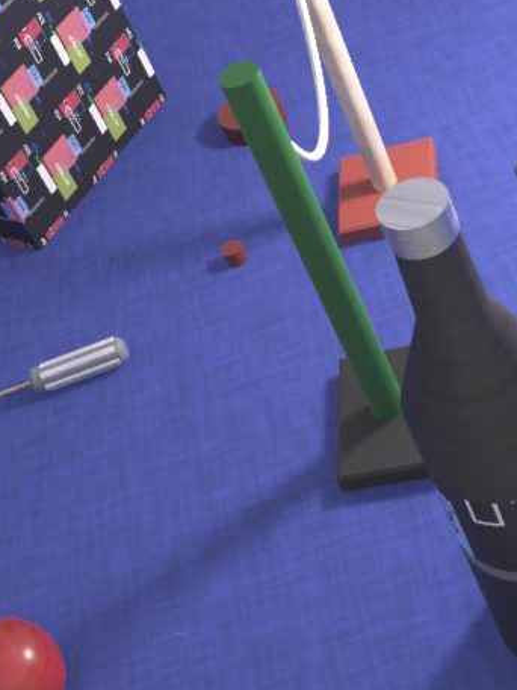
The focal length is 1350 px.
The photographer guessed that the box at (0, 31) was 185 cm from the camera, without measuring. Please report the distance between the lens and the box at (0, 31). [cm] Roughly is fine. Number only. 104
